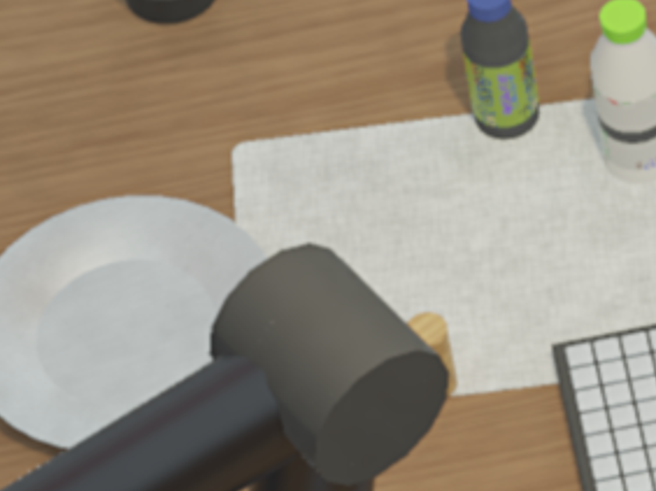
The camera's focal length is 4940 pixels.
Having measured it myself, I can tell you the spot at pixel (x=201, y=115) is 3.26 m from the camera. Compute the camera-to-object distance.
3.26 m.
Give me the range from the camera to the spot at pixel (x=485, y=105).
3.19 m.
